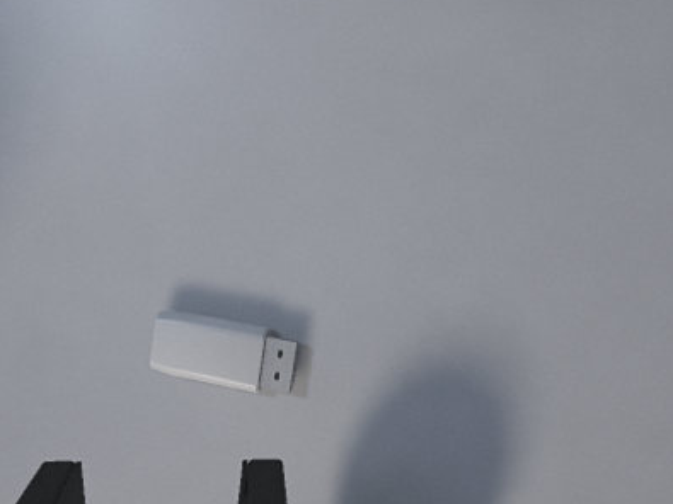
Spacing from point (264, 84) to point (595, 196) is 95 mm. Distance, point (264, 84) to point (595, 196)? 95 mm
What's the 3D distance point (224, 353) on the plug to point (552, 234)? 95 mm
